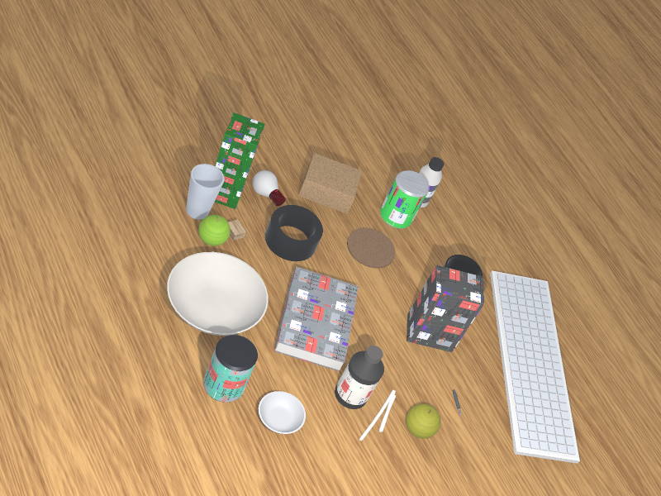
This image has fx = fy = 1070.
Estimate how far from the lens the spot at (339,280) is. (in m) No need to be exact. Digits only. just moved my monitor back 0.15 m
2.1
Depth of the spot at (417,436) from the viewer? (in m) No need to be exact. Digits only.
1.9
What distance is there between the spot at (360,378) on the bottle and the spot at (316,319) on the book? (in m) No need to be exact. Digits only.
0.2
